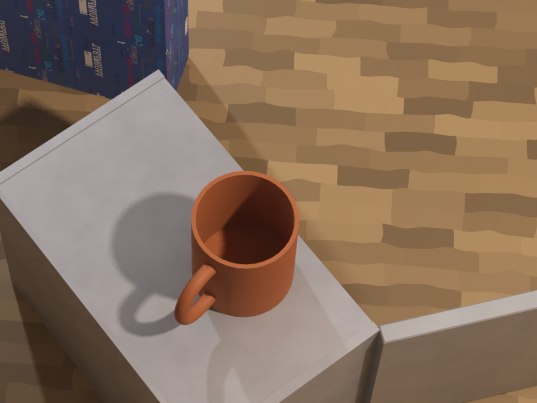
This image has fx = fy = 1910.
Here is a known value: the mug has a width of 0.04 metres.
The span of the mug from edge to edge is 0.04 metres.
